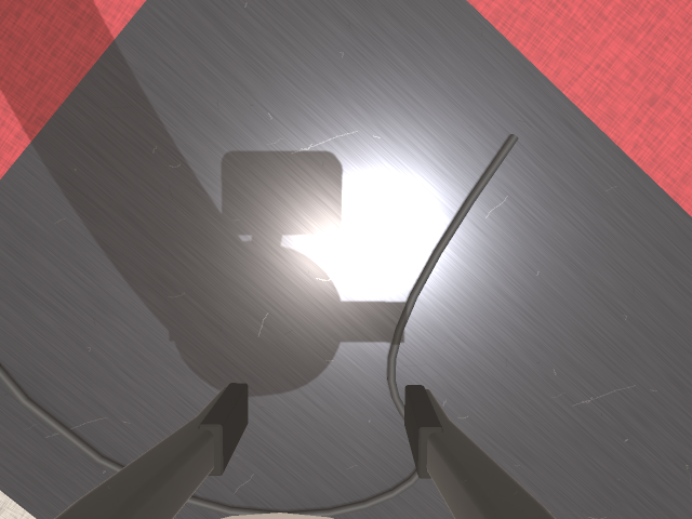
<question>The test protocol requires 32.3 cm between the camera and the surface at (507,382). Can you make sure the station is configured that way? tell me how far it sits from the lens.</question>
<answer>roughly 26.5 cm</answer>
